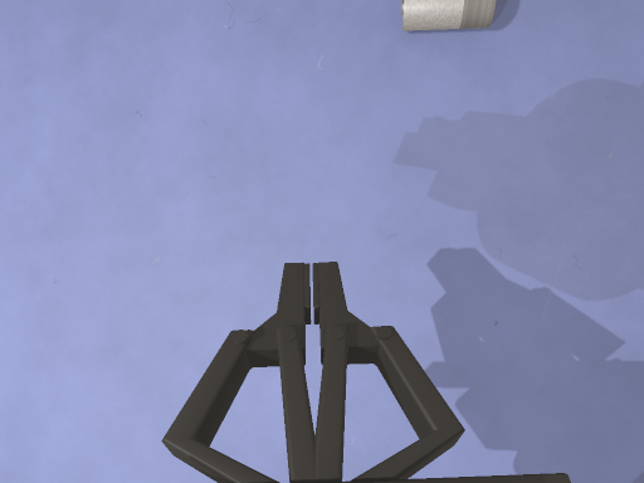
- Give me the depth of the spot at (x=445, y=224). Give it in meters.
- approximately 0.241 m
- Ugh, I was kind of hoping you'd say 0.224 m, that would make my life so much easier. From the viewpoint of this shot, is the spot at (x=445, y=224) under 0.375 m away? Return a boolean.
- true
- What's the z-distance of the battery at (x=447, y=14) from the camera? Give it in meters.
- approximately 0.23 m
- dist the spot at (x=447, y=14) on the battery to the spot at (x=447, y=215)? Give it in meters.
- approximately 0.114 m
